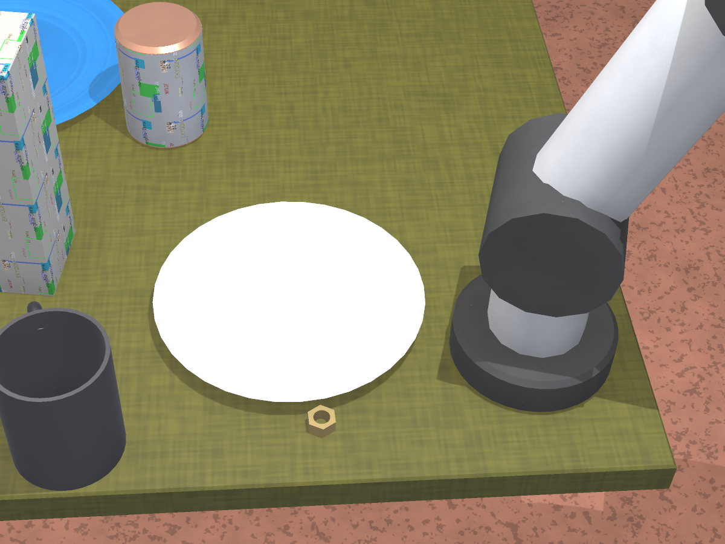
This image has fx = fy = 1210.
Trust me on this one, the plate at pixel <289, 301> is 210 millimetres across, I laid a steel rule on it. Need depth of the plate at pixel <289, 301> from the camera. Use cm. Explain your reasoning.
Actual size = 21.0 cm (given)
Edges: (153, 301), (425, 301)
Size in the image = 425 - 153 = 272 px
Distance from the camera = focal length * actual size / size in the image = 1210 * 21.0 / 272 = 93.4 cm
